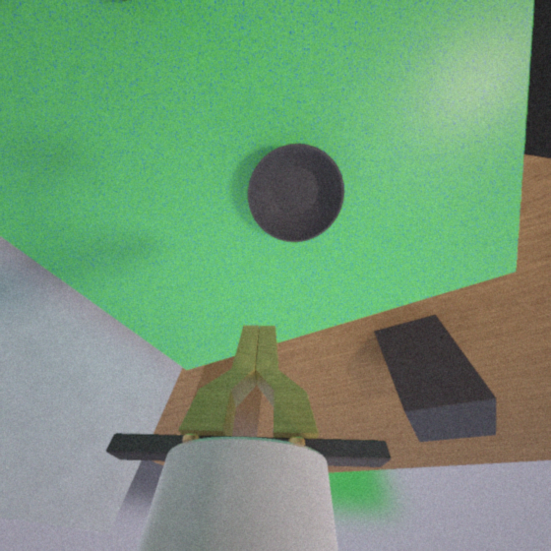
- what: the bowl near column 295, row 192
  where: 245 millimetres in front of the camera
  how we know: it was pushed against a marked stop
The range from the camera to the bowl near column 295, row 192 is 245 millimetres.
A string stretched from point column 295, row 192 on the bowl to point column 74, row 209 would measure 287 millimetres.
